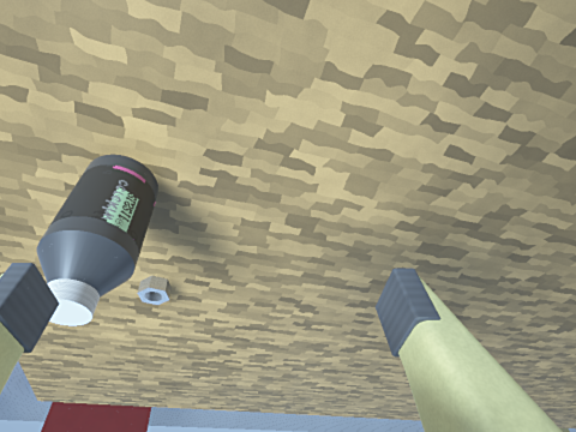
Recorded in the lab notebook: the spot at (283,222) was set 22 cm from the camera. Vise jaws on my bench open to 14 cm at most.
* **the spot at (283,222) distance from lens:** 22 cm
